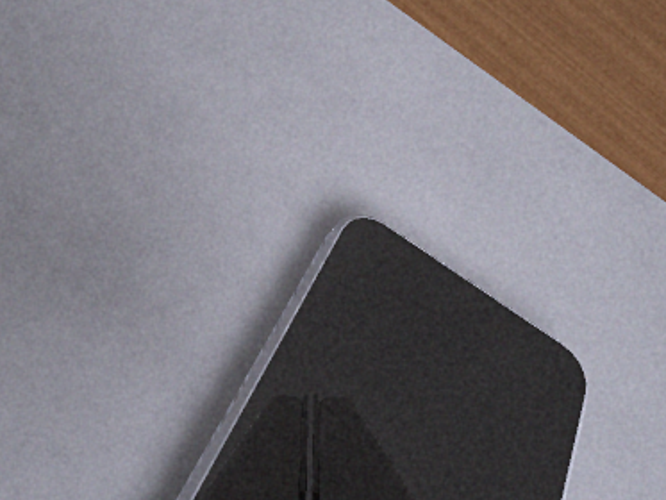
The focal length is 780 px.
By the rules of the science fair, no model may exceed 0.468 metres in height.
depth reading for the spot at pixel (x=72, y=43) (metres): 0.194
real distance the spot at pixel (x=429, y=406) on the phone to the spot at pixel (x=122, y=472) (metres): 0.069
